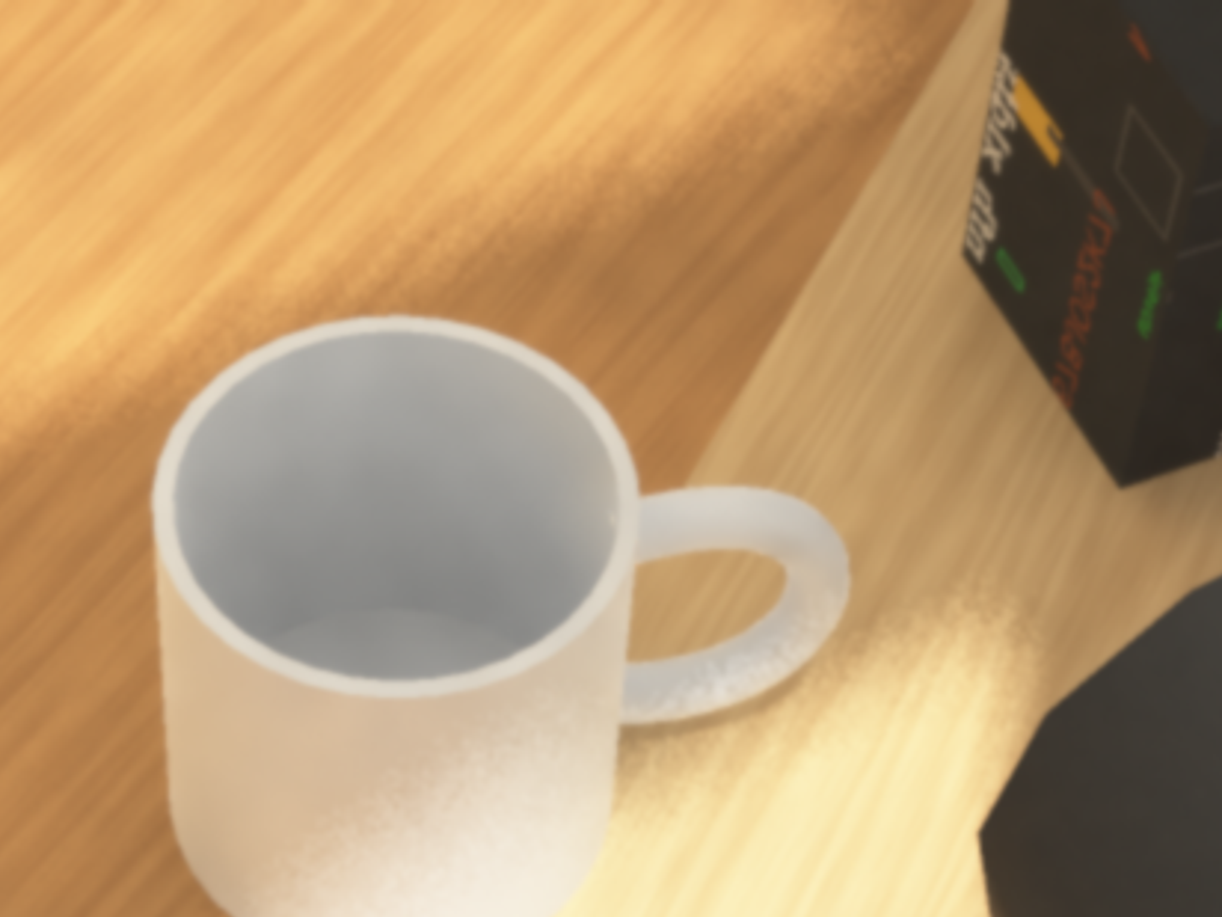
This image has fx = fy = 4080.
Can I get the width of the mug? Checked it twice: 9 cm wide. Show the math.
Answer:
Real size ~ 9.0 cm (given)
There's nothing to calculate: the width is 9.0 cm.
